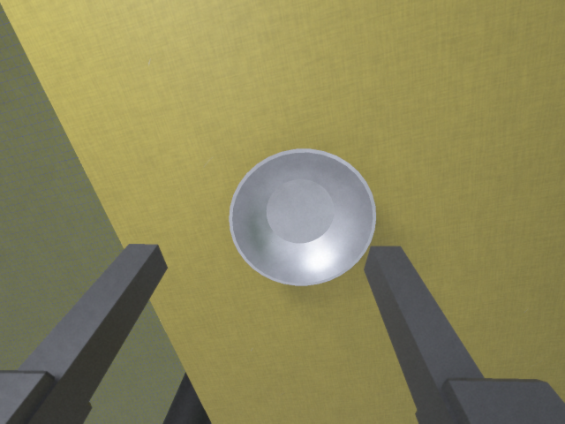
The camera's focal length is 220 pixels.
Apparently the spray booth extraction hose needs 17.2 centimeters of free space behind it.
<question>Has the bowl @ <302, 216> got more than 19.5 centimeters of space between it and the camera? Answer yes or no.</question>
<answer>Yes</answer>
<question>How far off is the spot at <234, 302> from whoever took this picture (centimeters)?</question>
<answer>28.4</answer>
